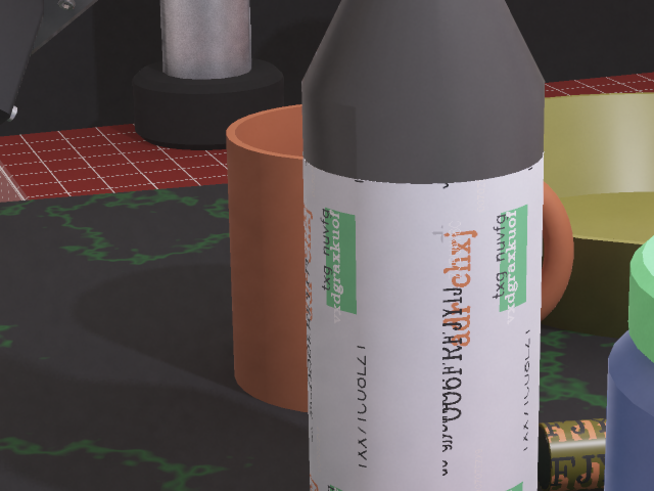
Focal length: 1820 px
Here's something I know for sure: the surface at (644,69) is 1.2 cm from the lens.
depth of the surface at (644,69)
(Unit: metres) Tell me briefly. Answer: It looks closer to 1.181m, so I'd double-check that 1.2 cm.
